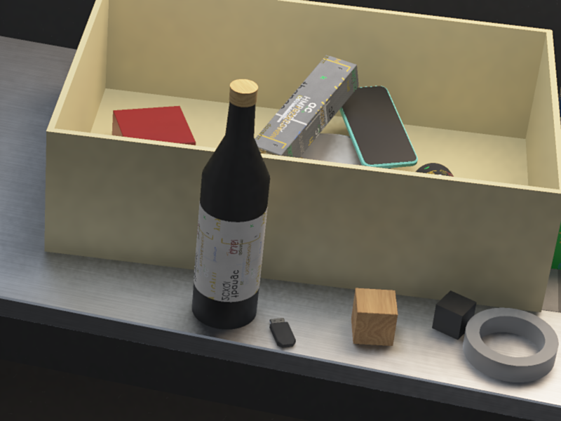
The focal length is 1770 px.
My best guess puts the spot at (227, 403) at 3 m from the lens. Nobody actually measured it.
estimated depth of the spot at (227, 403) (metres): 3.1
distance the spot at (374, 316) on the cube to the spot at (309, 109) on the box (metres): 0.4
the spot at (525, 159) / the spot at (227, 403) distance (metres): 0.9
